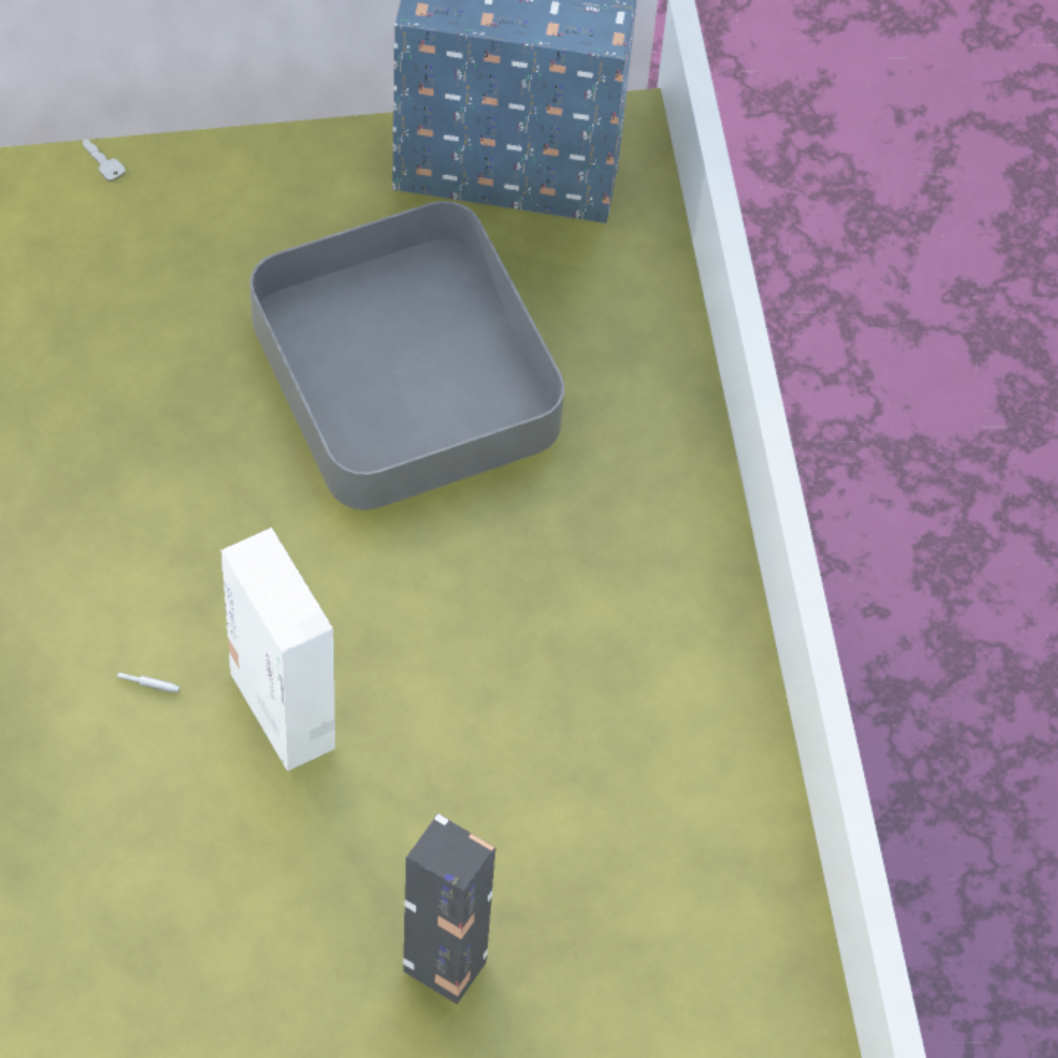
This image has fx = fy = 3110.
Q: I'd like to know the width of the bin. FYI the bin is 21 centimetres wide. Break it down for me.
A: Physical size ≈ 21.0 cm (from the question)
Answer: 21.0 cm
